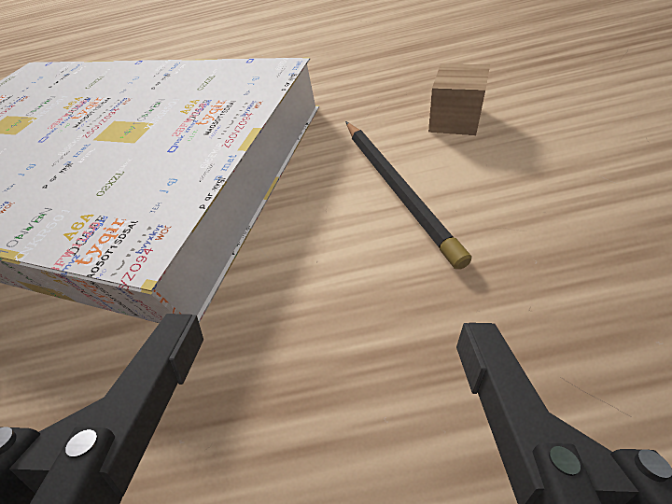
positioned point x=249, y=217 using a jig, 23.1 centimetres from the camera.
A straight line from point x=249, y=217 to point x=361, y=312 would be 10.4 centimetres long.
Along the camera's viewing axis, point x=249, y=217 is 23.1 centimetres out.
